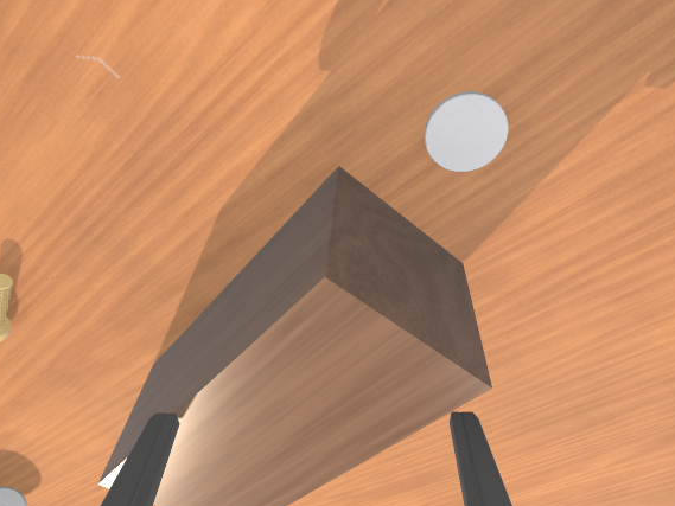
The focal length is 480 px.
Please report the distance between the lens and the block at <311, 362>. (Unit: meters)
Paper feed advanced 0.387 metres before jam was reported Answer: 0.096
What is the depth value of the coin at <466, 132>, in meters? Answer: 0.106
